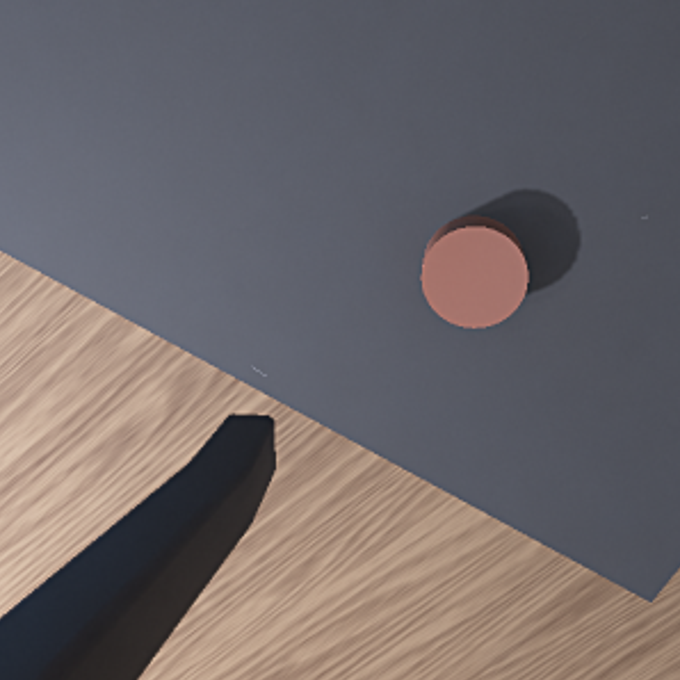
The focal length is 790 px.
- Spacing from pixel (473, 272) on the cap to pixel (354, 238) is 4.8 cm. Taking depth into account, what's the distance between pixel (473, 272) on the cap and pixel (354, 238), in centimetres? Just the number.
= 4.8
